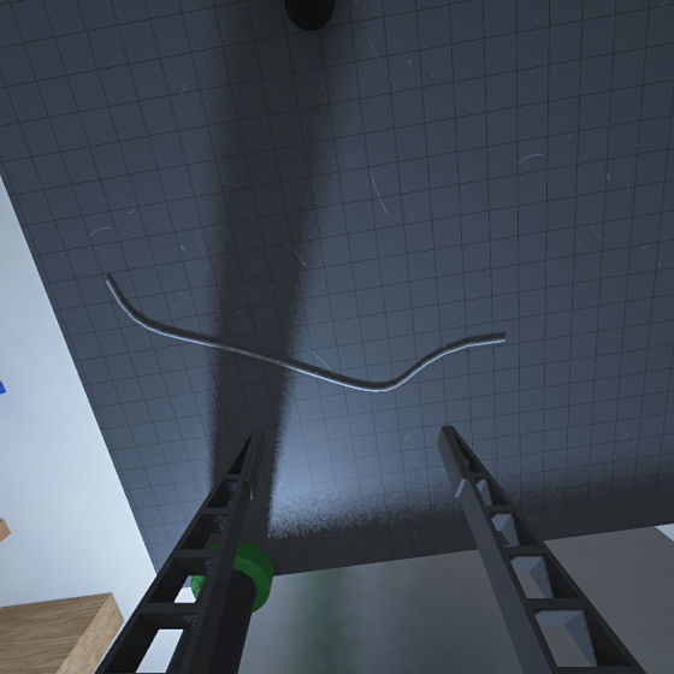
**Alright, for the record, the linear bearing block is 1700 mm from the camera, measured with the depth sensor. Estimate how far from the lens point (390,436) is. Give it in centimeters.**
29.8 cm.

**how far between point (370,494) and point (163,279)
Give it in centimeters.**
30.4 cm.

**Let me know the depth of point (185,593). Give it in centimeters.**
141.6 cm.

